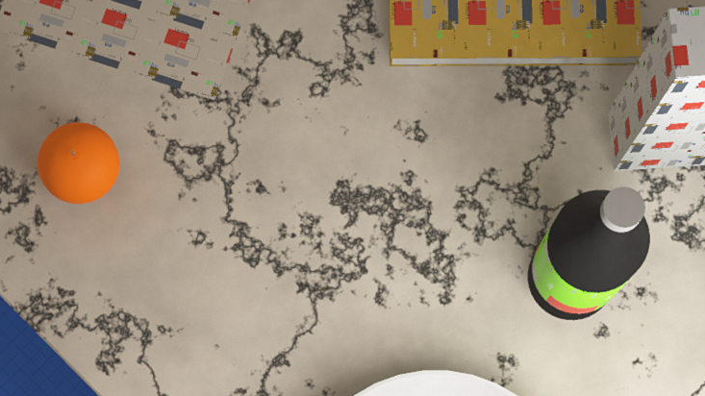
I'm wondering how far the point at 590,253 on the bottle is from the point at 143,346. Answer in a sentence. The straight-line distance between the point at 590,253 on the bottle and the point at 143,346 is 0.42 metres.
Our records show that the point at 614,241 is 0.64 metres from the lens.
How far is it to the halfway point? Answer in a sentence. Going by the figure you gave, it's 0.32 metres.
